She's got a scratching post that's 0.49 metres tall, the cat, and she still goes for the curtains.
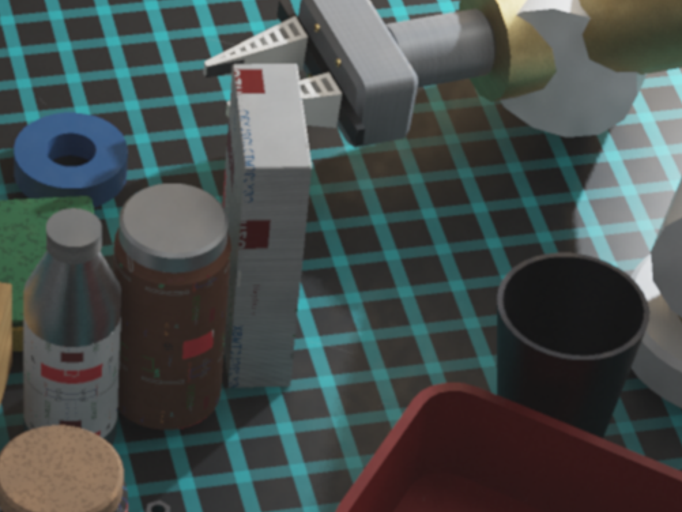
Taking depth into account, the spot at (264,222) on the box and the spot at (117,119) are 0.28 metres apart.
